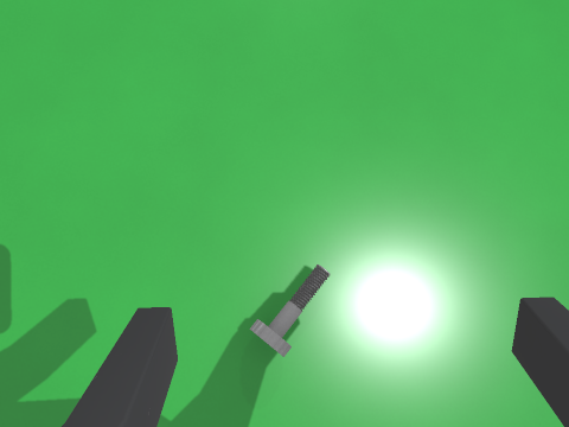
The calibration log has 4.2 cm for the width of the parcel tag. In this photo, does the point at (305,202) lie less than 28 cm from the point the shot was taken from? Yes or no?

yes

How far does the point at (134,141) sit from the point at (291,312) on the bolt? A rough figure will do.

approx. 8 cm

